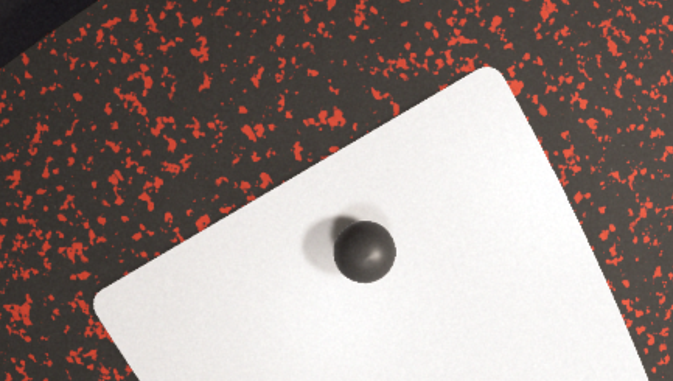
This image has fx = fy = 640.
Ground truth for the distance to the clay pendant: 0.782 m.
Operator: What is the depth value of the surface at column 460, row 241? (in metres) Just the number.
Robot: 0.454
